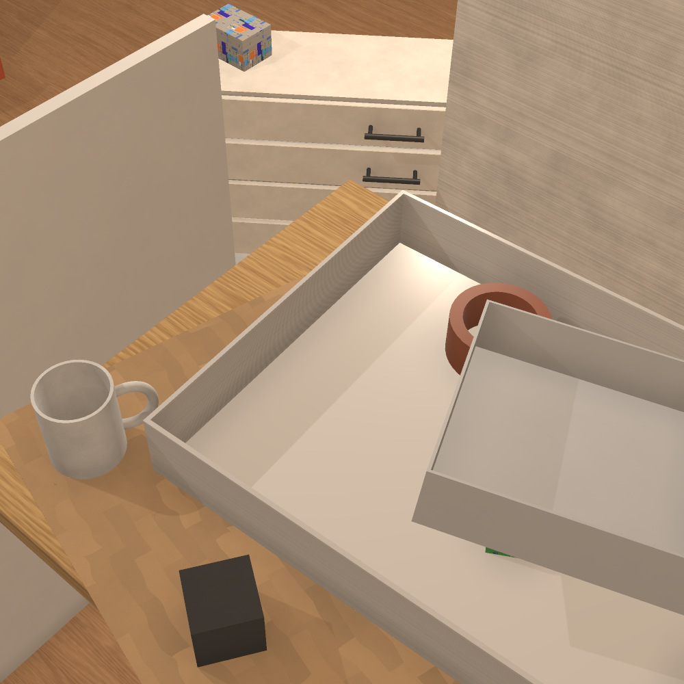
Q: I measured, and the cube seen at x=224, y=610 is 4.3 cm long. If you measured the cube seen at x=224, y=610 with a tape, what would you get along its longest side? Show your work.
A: True size ≈ 4.3 cm, as given
There's nothing to calculate: the length is 4.3 cm.
